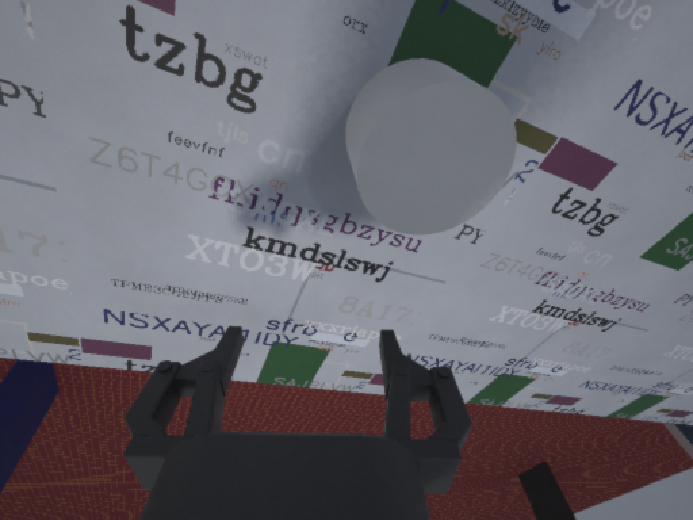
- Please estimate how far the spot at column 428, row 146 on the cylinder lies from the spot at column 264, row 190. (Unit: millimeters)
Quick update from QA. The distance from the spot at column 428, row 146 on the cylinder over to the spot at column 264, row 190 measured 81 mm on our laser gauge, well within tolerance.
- Using the given value, 81 mm.
